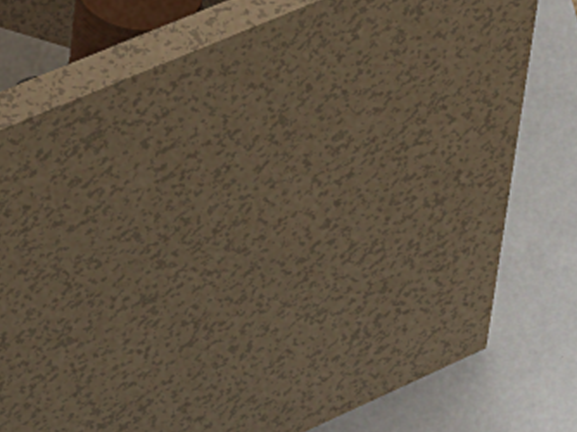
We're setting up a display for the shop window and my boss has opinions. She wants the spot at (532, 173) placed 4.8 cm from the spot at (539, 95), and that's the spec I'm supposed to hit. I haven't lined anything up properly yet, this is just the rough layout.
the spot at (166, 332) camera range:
97.9 cm
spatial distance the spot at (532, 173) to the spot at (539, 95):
3.9 cm
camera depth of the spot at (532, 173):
115 cm
